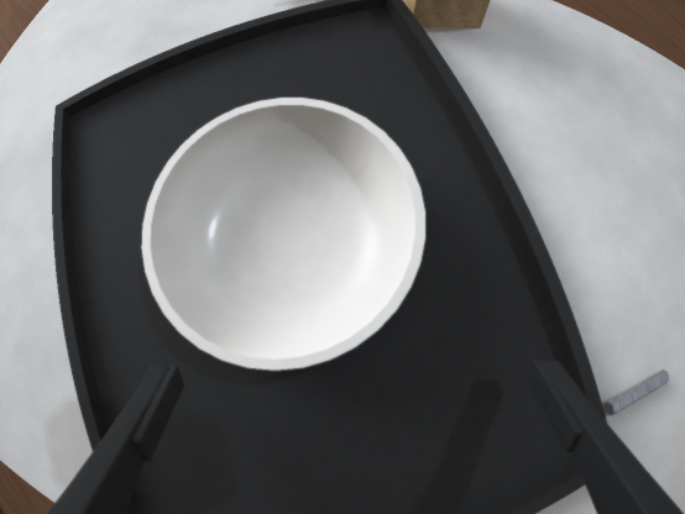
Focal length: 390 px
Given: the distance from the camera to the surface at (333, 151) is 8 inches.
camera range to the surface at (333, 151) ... 8 inches.
